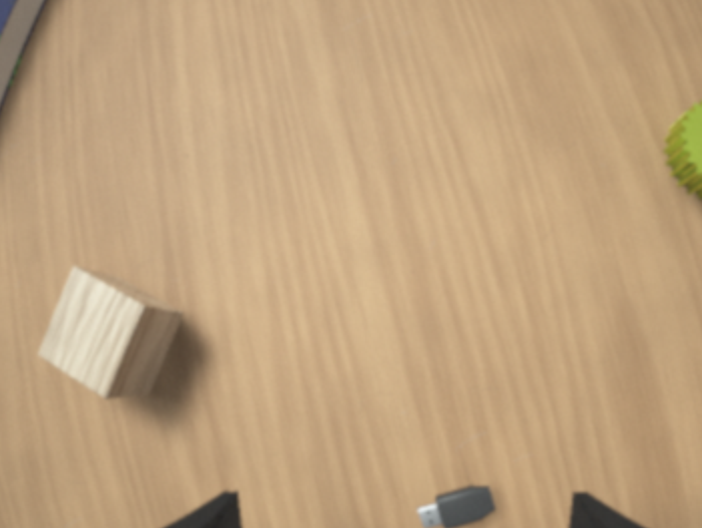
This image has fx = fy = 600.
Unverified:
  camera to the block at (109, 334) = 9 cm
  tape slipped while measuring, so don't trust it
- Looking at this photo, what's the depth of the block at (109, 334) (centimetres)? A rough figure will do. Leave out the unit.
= 19
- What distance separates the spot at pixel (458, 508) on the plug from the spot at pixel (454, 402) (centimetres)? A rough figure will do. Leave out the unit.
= 4
